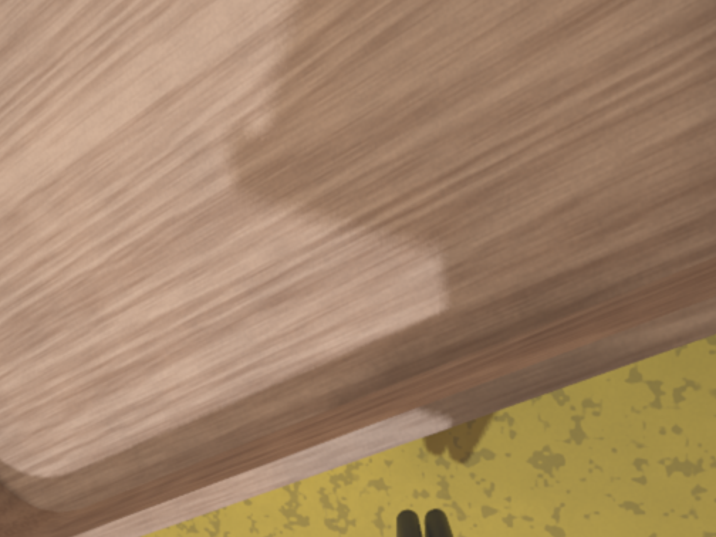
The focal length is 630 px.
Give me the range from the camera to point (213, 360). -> Estimated at 15.8 cm.
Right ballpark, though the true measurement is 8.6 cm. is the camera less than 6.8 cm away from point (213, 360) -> No.
